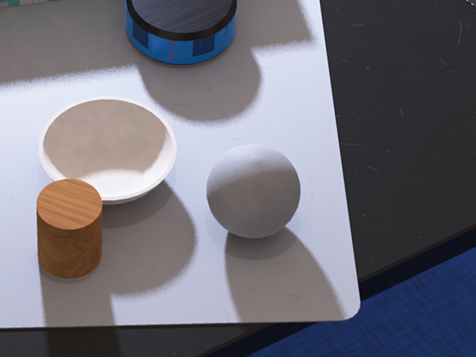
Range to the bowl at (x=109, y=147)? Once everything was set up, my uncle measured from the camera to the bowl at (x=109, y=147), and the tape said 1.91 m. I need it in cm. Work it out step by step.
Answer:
Depth ≈ 191.0 cm (as stated)
Answer: 191.0 cm
